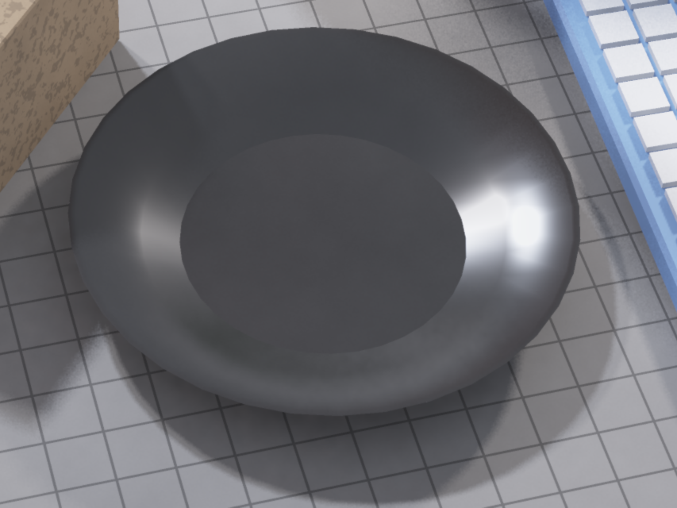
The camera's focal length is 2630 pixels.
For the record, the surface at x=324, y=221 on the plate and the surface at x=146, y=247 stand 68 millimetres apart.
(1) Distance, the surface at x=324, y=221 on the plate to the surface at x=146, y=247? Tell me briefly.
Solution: I get 68 millimetres.
